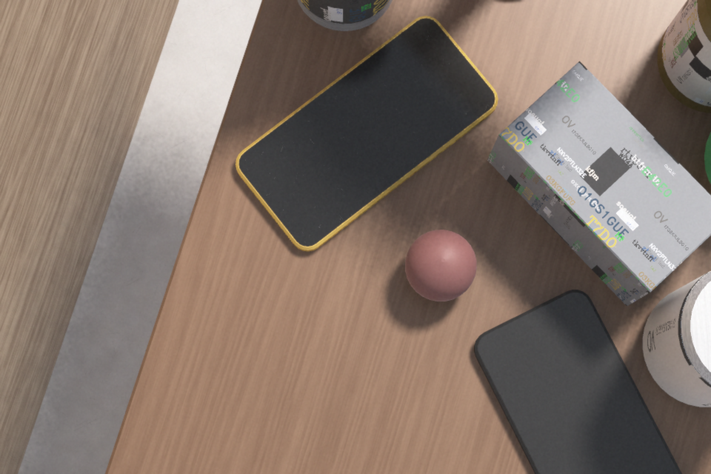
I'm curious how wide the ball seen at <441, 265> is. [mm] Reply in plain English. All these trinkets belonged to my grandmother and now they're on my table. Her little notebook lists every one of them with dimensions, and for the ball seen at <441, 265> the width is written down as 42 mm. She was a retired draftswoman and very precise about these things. Using the given value, 42 mm.
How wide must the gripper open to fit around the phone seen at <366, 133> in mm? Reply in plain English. 76 mm
